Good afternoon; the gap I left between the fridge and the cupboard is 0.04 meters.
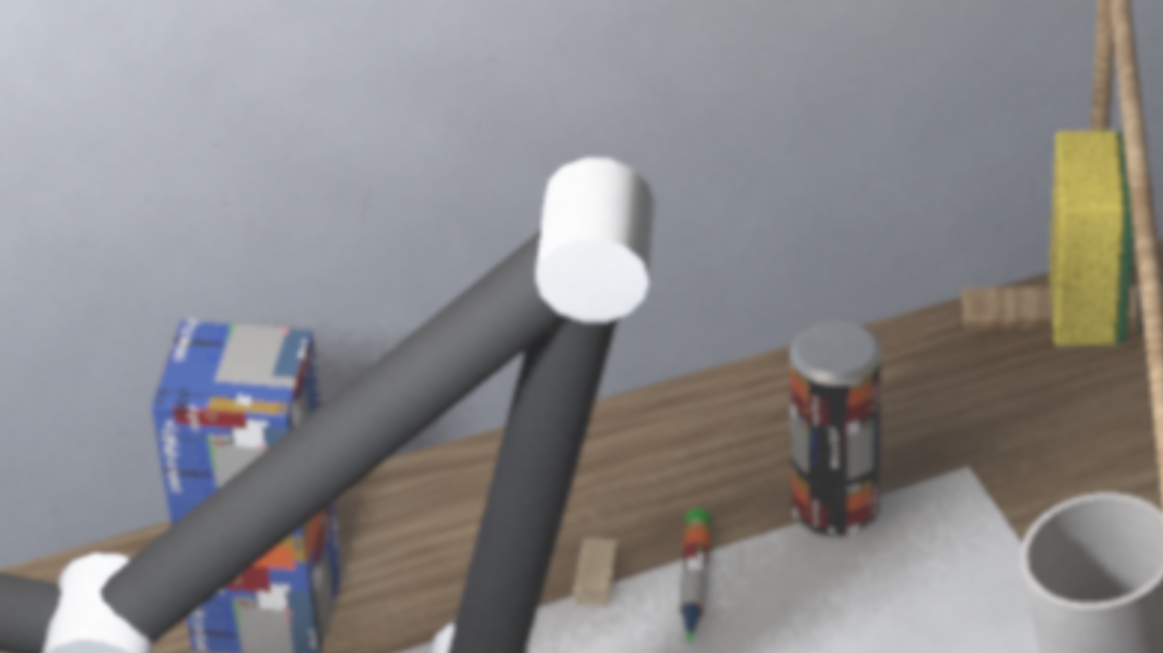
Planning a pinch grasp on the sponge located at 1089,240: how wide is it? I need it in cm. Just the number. 4
